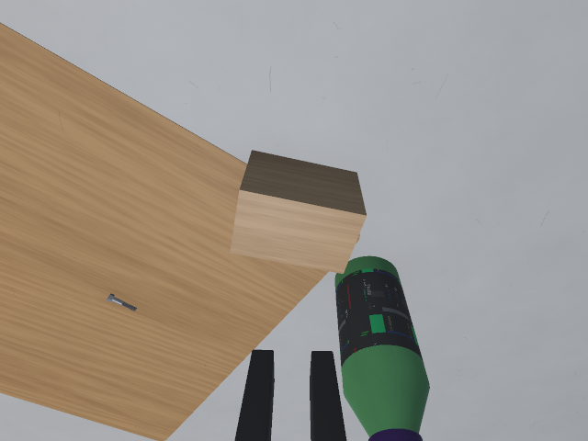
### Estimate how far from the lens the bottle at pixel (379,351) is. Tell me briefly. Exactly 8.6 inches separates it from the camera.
It's 8.6 inches away.

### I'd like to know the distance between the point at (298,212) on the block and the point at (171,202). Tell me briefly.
I get 4.3 inches.

